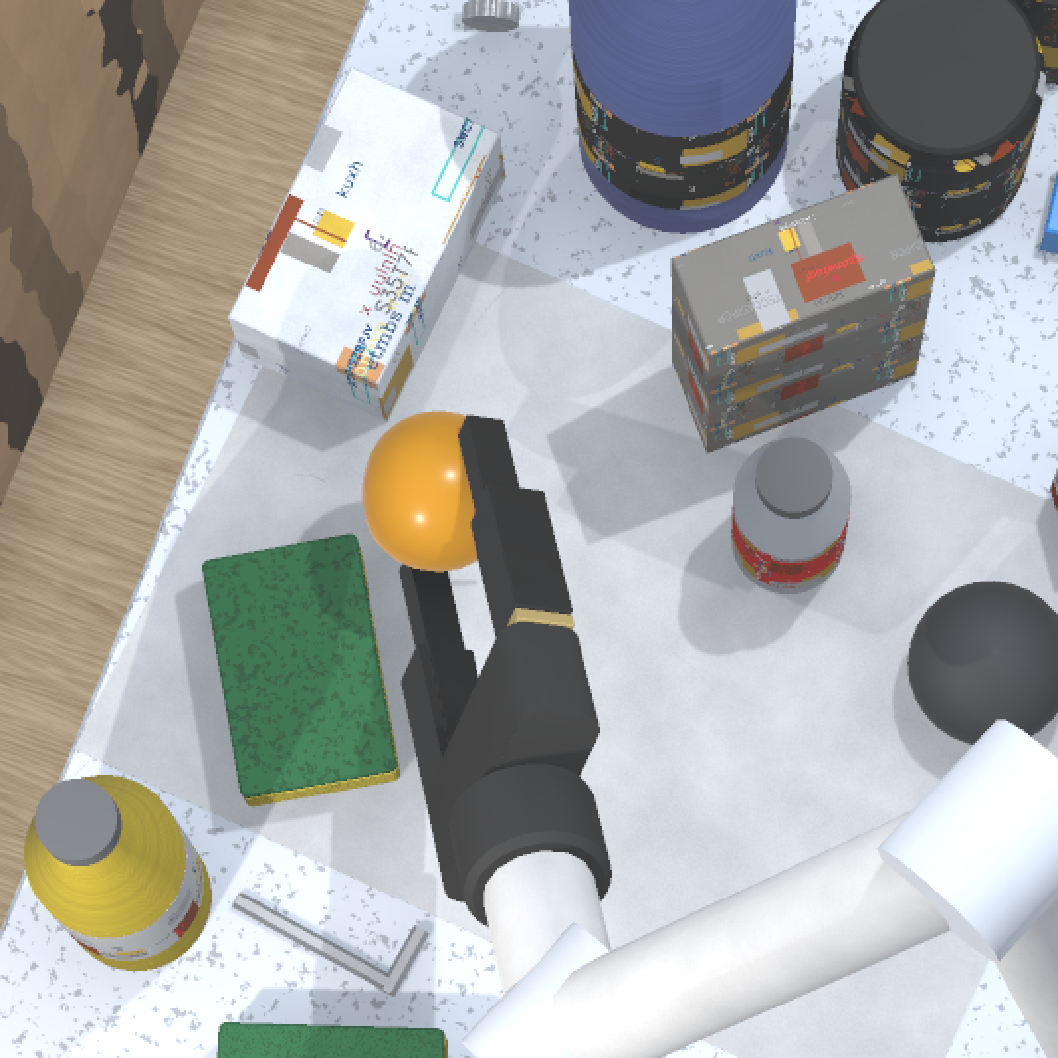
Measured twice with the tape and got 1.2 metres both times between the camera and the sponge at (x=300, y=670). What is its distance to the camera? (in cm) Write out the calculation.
Depth = 120.0 cm (as stated)
So the depth is 120.0 cm.
